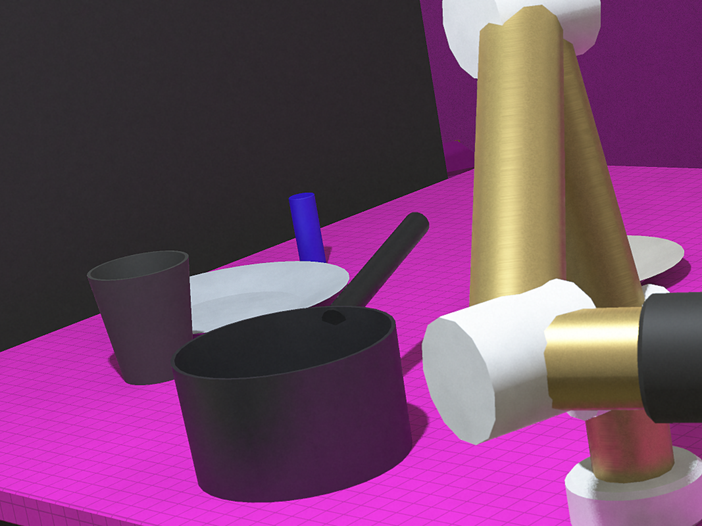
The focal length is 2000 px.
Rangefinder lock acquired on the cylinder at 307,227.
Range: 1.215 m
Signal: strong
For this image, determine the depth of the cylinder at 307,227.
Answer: 1.215 m
